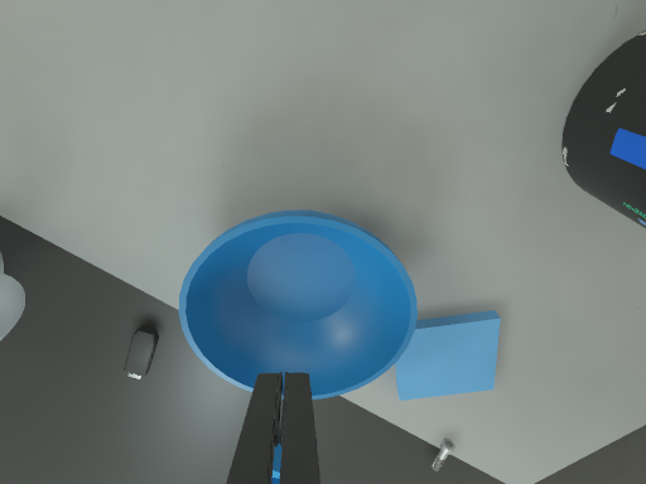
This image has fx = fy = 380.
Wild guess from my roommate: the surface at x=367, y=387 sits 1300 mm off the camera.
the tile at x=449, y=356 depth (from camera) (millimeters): 226
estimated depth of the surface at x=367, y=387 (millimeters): 249
